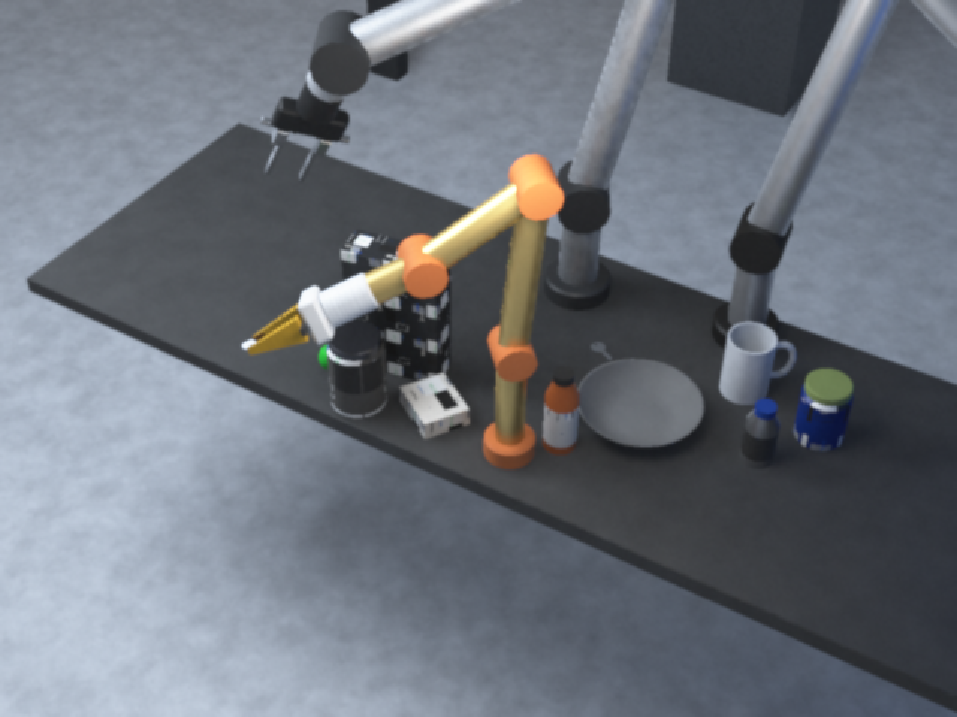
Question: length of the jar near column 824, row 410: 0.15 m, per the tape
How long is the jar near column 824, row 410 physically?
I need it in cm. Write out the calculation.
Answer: True span = 15.0 cm (given)
So the length is 15.0 cm.
